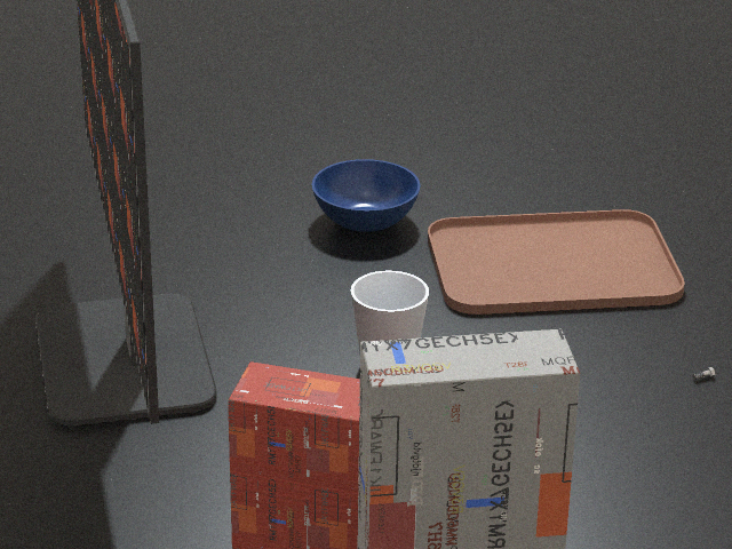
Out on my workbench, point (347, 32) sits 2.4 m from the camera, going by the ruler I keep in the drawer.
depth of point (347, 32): 2.4 m.
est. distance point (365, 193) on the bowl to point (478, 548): 0.77 m.
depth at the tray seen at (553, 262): 1.92 m.
